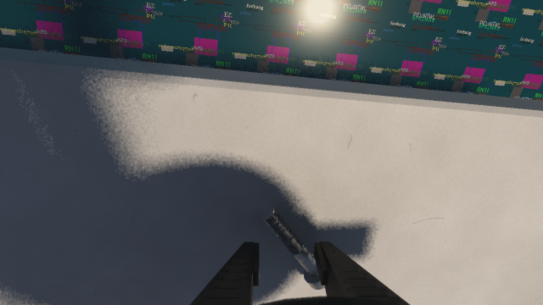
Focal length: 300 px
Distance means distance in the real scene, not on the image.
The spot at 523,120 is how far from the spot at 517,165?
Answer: approximately 1.9 cm
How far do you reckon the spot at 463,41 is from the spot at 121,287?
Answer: approximately 89.5 cm
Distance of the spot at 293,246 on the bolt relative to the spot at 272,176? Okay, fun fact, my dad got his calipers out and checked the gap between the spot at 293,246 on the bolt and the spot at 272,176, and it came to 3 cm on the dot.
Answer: 3 cm
